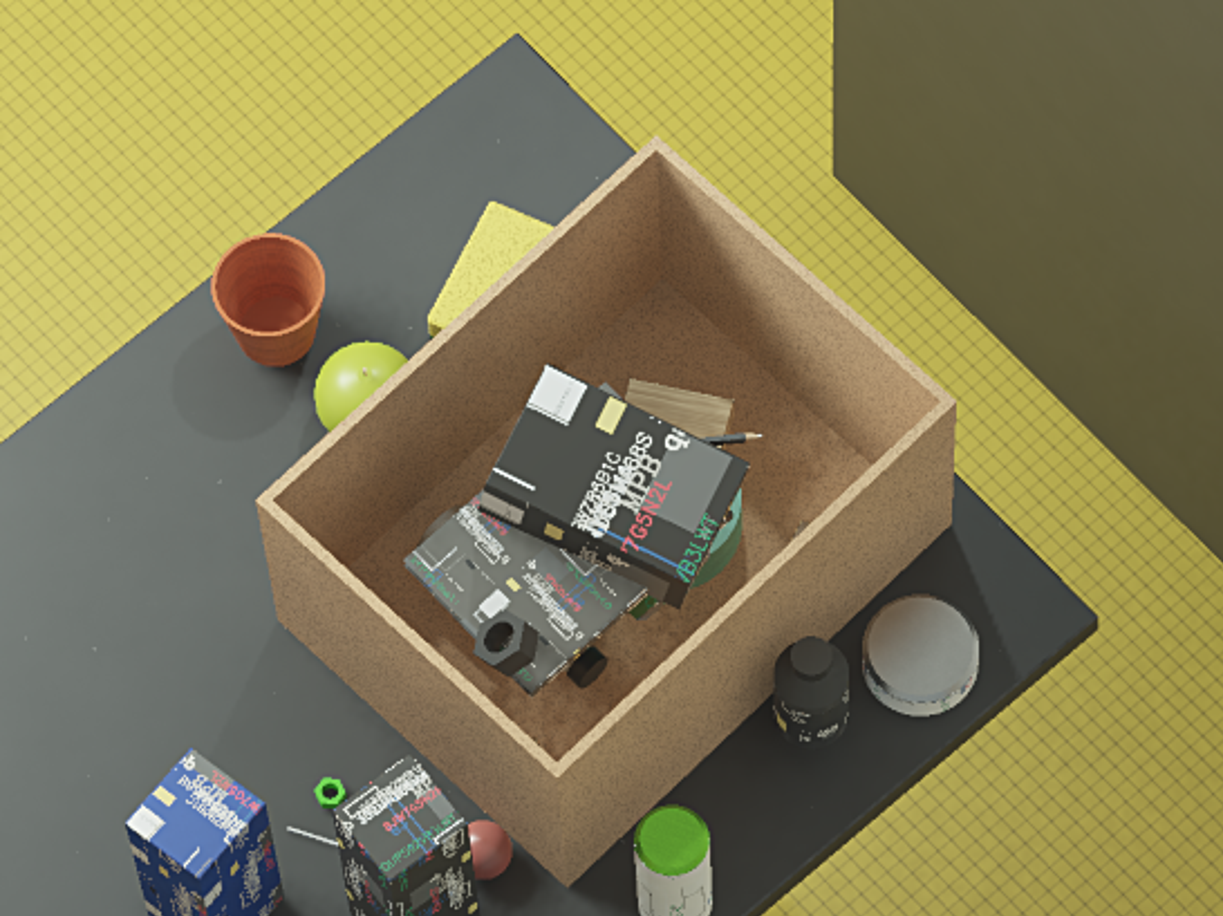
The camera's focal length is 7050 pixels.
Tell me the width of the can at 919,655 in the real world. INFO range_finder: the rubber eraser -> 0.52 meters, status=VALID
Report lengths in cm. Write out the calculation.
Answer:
Distance ≈ 512.4 cm
Edges: (863, 655), (977, 655)
Span in pixels = 977 - 863 = 114 px
Physical span = distance * span in pixels / focal length = 512.4 * 114 / 7050 = 8.3 cm
